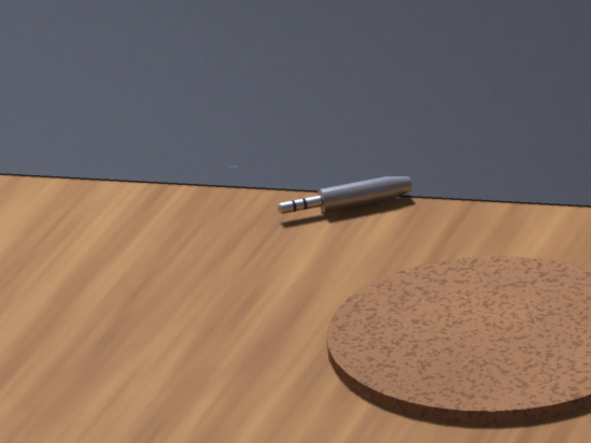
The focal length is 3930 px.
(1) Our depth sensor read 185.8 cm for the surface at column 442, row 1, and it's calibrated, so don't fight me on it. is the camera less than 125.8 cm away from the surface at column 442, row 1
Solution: No.
